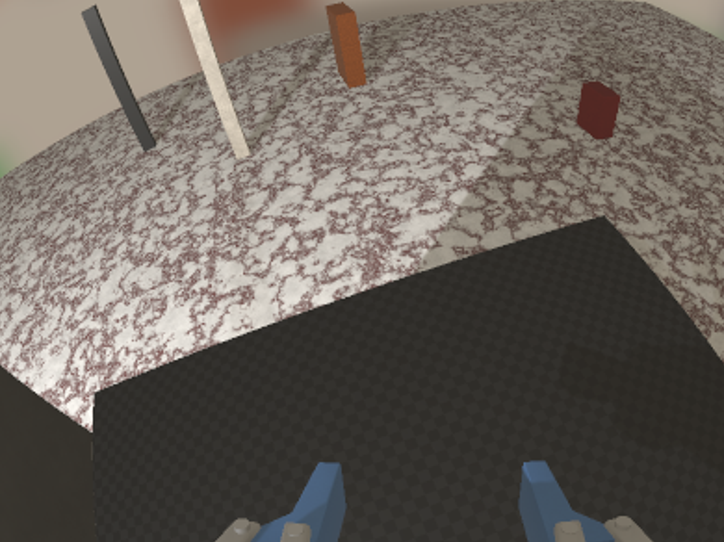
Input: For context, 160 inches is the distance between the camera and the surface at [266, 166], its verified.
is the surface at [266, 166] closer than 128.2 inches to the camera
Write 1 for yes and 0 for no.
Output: 0
